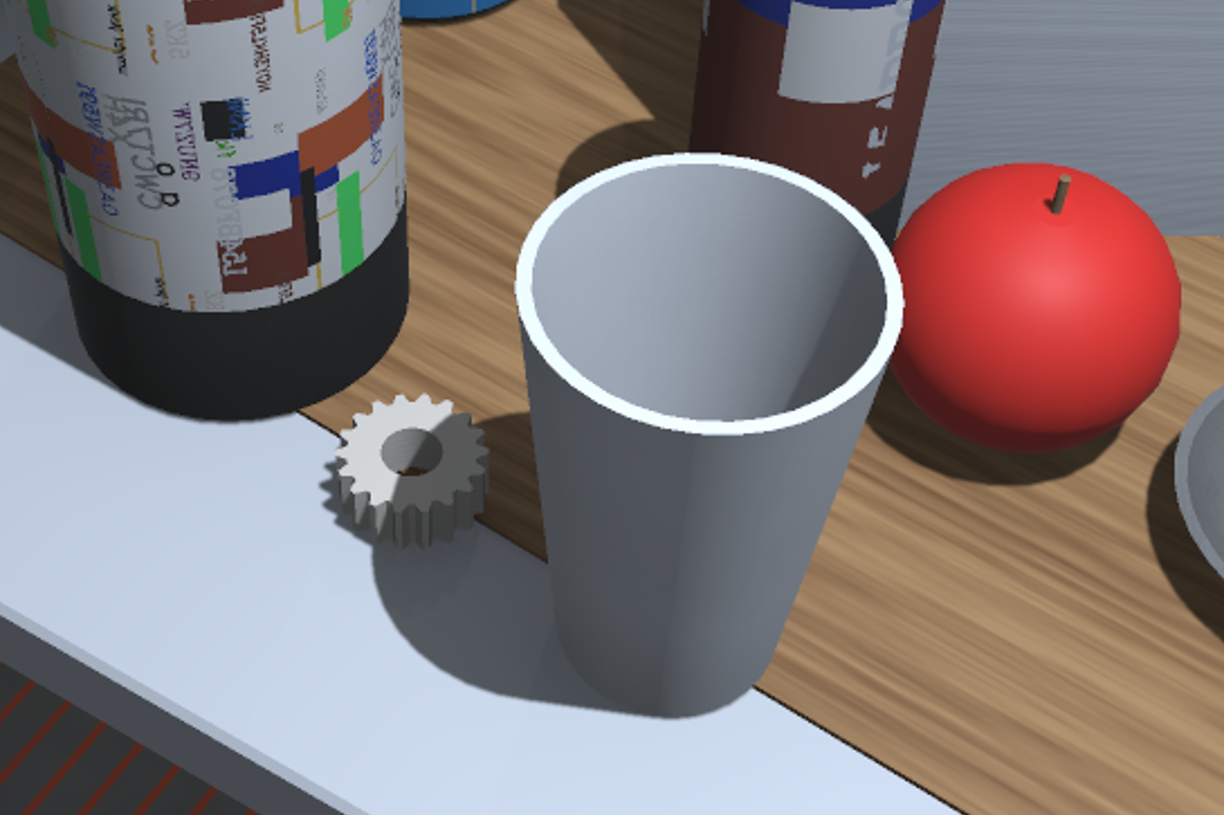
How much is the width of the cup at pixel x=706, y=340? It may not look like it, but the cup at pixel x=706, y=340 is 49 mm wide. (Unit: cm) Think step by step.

Actual size = 4.9 cm, as given
There's nothing to calculate: the width is 4.9 cm.
